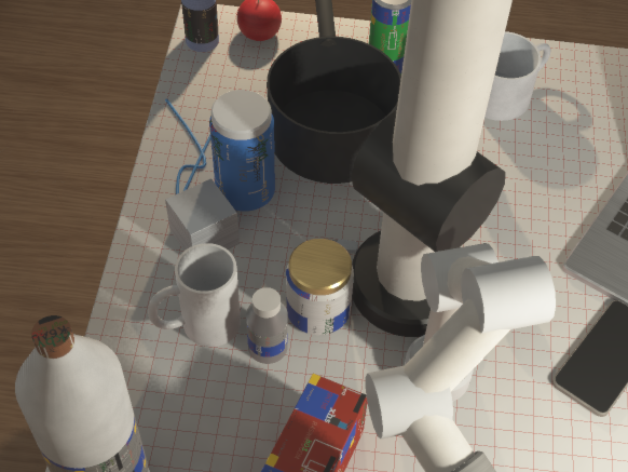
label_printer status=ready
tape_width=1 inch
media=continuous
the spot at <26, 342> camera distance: 75 inches
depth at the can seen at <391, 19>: 52 inches
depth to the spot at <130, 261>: 48 inches
